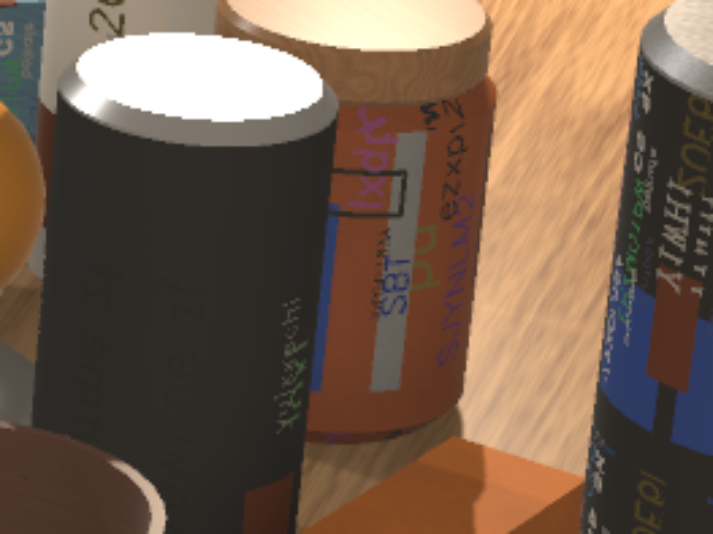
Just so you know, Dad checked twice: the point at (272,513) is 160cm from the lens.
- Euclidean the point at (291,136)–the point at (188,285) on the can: 5.5cm
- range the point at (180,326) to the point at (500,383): 24.8cm
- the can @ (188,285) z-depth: 155.3cm
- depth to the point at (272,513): 160cm
